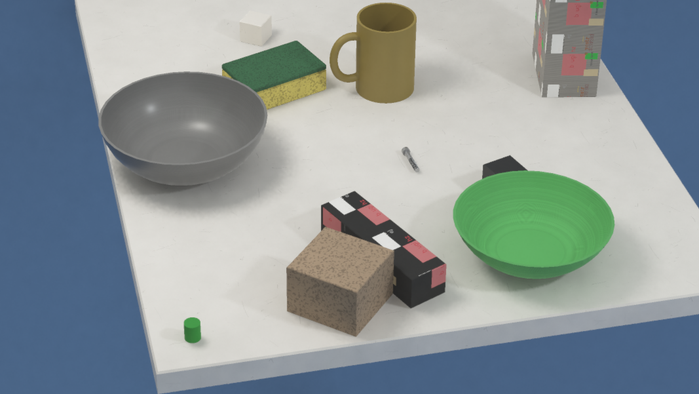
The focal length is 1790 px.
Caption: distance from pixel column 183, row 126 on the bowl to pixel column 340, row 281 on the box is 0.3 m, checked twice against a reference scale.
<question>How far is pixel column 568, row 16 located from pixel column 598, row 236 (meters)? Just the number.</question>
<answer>0.25</answer>
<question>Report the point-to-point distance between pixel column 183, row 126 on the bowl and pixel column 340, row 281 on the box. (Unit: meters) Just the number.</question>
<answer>0.3</answer>
